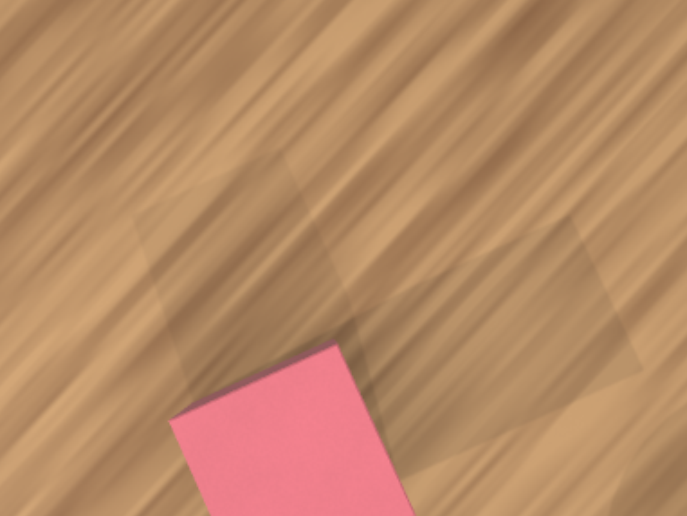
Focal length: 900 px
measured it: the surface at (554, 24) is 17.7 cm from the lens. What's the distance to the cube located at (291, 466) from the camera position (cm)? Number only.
14.1
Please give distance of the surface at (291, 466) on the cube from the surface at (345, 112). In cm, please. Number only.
7
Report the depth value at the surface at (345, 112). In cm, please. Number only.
17.5
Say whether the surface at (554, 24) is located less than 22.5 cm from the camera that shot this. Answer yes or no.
yes
